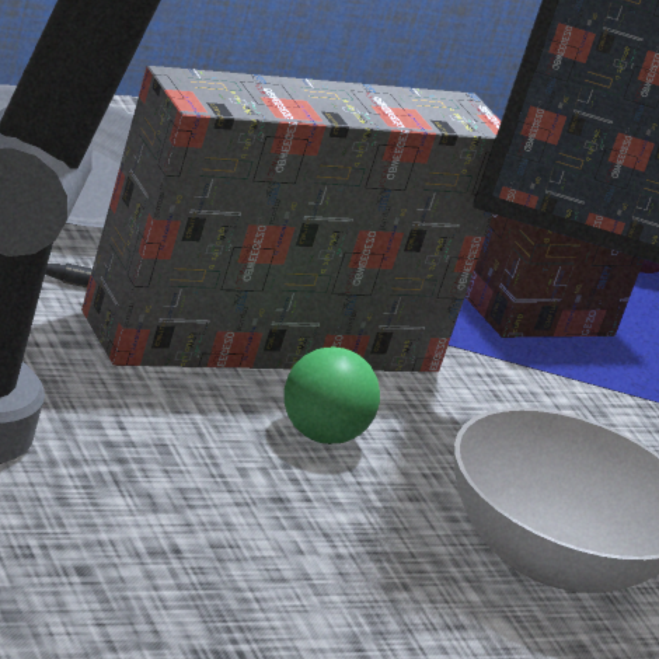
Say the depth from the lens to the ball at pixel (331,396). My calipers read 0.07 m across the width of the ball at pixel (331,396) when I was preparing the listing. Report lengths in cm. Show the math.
Real size = 7.0 cm (your figure)
Edges: (283, 396), (379, 396)
Size in pixels = 379 − 283 = 96 px
Focal length ≈ 2470 px
Depth = focal length × real size ÷ size in pixels = 2470 × 7.0 ÷ 96 = 180.1 cm
